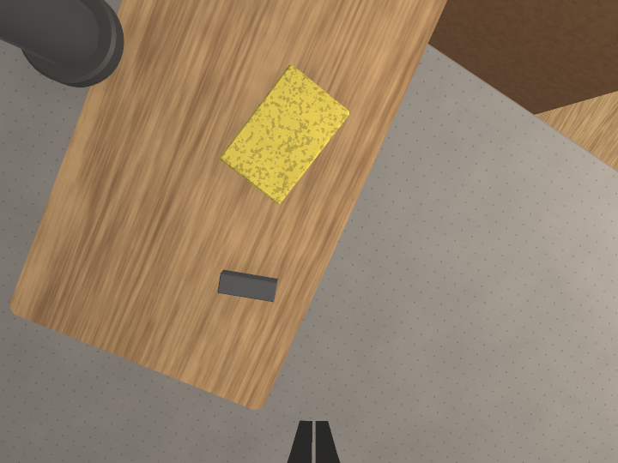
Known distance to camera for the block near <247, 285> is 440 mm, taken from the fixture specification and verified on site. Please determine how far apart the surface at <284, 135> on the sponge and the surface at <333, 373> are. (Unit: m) 0.273 m
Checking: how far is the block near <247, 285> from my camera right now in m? 0.44 m
